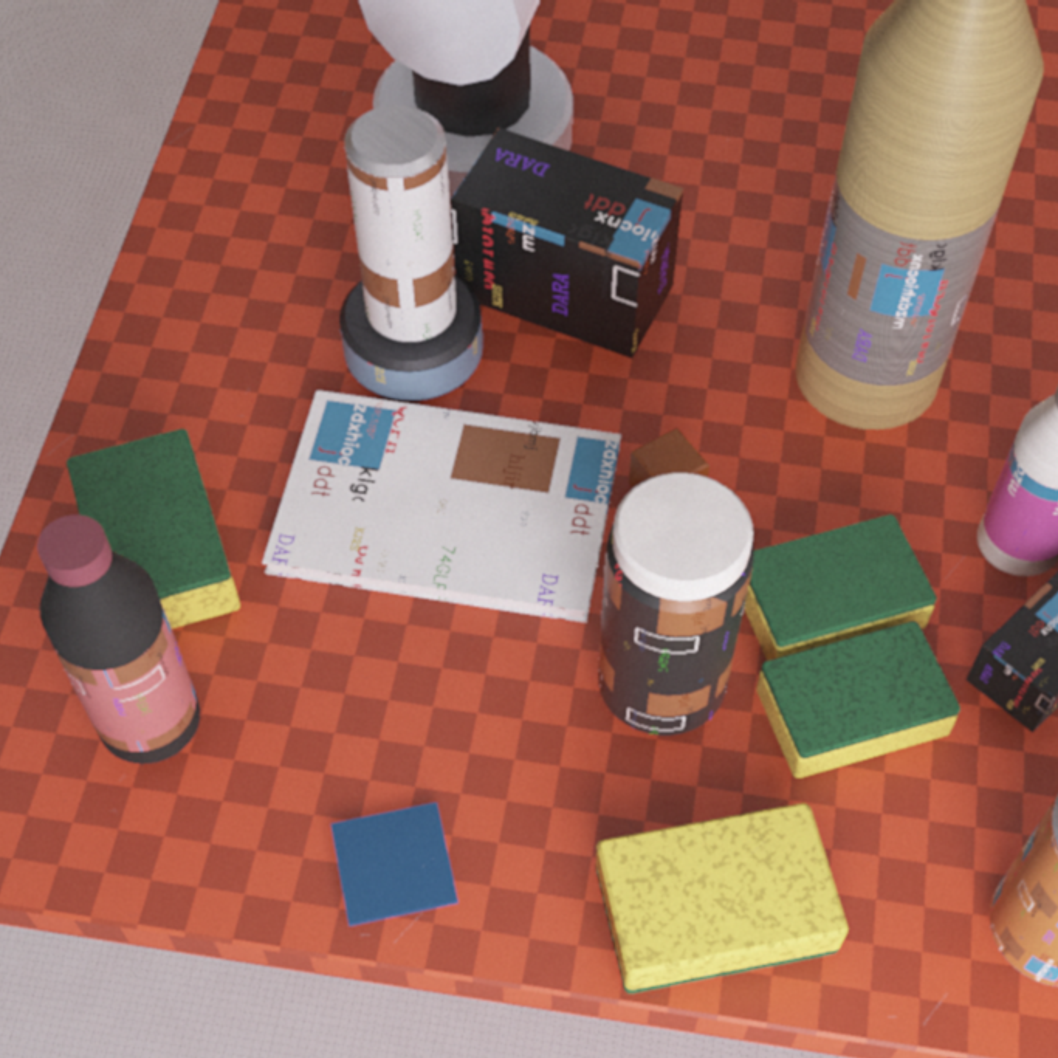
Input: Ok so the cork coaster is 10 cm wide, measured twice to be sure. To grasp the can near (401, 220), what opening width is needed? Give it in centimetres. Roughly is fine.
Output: Close to 5 cm.
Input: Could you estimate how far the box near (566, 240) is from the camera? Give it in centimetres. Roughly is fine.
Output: It's about 93 cm away.
